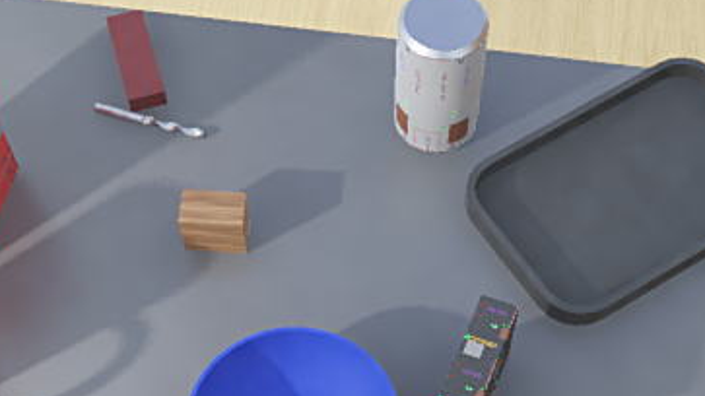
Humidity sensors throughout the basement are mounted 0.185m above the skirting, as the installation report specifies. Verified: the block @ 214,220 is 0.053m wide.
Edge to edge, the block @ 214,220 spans 0.053m.
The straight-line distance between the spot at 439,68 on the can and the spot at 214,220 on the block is 0.202m.
